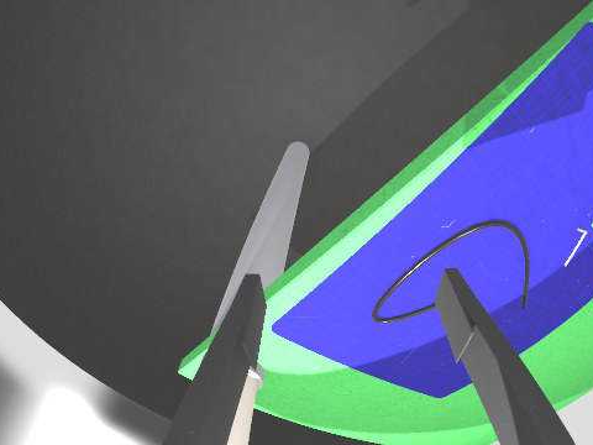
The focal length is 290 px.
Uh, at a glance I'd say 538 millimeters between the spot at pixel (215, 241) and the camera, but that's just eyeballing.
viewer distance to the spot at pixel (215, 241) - 1411 millimeters
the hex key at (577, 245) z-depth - 208 millimeters
